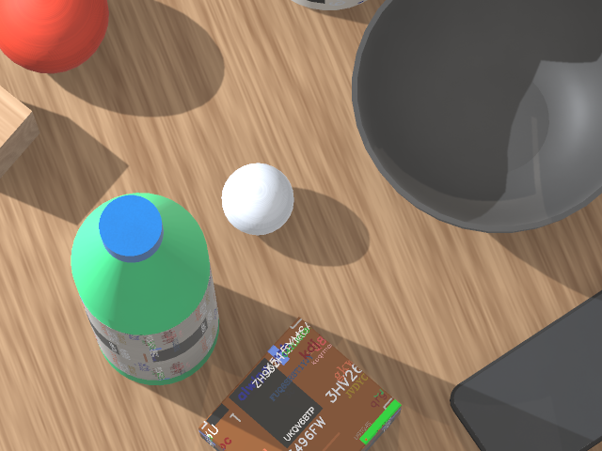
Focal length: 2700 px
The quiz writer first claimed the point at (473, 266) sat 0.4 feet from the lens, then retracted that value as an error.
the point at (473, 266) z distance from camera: 4.9 feet
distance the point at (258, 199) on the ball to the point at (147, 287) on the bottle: 0.6 feet
